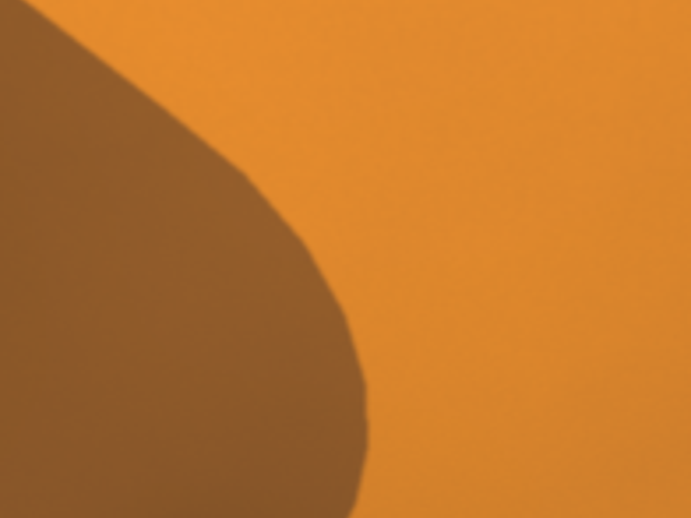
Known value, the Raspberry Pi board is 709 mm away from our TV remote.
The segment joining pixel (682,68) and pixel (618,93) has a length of 5 mm.
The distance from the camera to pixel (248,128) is 96 mm.
